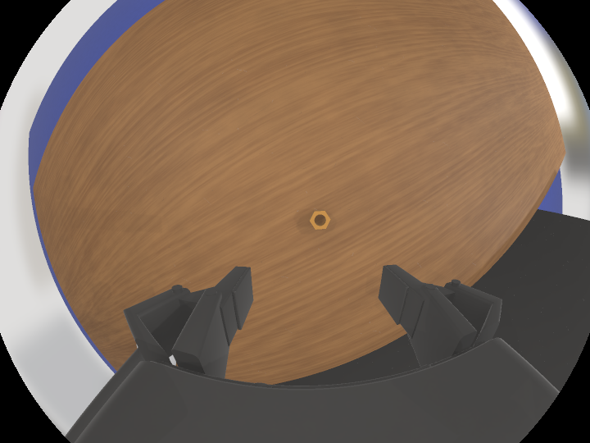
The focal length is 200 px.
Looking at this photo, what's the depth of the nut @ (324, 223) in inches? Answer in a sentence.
In camera coordinates, the nut @ (324, 223) has a depth of 8.2 inches.
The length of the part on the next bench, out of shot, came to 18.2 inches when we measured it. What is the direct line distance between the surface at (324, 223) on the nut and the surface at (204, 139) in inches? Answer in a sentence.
From the surface at (324, 223) on the nut to the surface at (204, 139) it is 6.7 inches.
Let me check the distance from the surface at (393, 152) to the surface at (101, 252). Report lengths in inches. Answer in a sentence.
As the crow flies, the surface at (393, 152) to the surface at (101, 252) is 19.3 inches.
